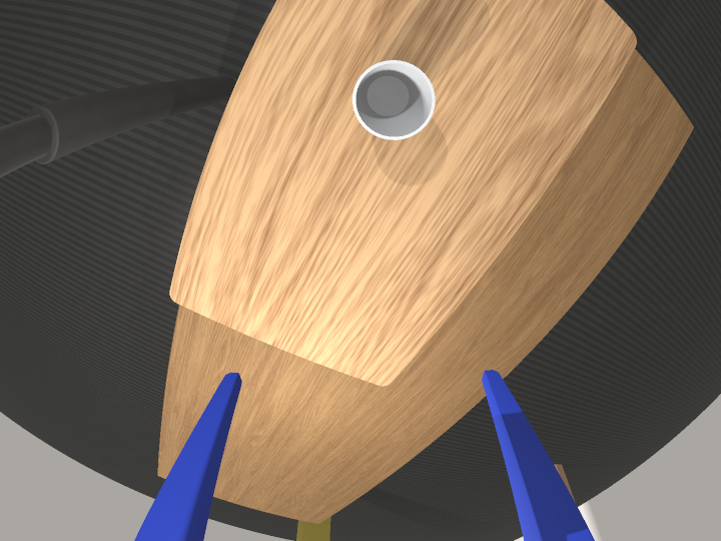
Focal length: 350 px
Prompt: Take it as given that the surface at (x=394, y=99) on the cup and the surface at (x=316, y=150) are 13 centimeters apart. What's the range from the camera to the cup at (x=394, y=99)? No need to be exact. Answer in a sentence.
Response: Seen from the camera, the cup at (x=394, y=99) lies at a depth of 44 centimeters.

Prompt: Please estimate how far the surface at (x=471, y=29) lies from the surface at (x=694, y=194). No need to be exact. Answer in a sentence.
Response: A straight line from the surface at (x=471, y=29) to the surface at (x=694, y=194) would be 221 centimeters long.

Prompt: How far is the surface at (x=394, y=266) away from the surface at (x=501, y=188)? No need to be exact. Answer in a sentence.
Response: A straight line from the surface at (x=394, y=266) to the surface at (x=501, y=188) would be 21 centimeters long.

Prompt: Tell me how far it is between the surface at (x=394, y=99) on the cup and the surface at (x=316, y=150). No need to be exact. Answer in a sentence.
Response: The straight-line distance between the surface at (x=394, y=99) on the cup and the surface at (x=316, y=150) is 13 centimeters.

